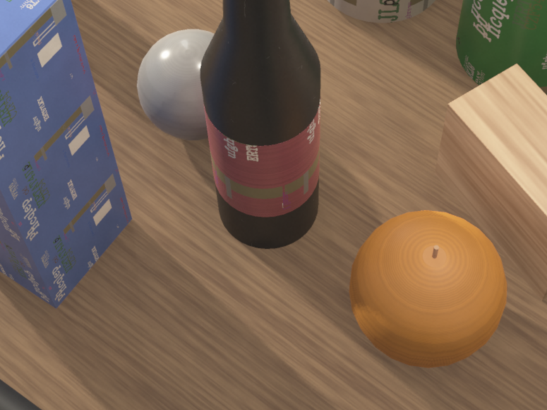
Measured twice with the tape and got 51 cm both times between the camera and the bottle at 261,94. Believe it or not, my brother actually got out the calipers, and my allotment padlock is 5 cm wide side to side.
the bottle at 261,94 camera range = 51 cm.
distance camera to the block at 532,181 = 57 cm.
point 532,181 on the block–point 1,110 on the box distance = 26 cm.
